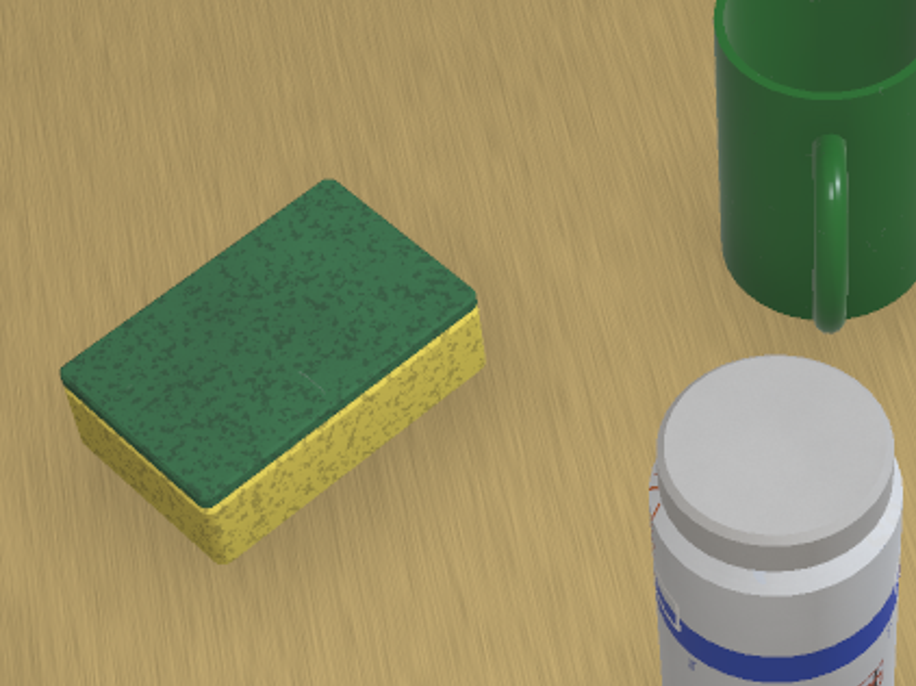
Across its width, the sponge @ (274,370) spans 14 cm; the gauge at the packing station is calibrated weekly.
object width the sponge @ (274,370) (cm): 14
